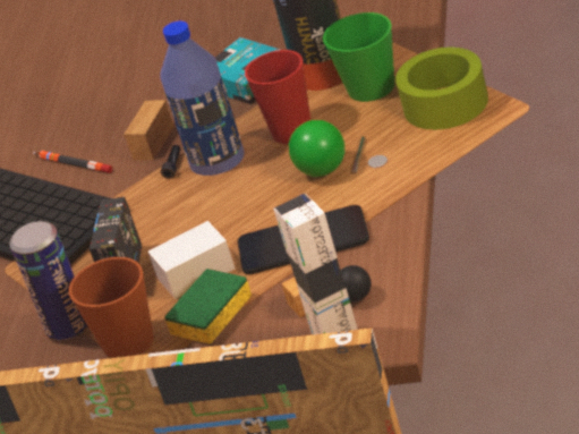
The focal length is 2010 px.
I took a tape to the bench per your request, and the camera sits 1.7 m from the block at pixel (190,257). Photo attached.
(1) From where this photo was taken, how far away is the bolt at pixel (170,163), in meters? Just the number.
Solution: 1.85
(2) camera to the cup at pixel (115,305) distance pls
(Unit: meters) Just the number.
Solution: 1.62
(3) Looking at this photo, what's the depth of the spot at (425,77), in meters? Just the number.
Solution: 1.86
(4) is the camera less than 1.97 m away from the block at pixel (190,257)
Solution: Yes.
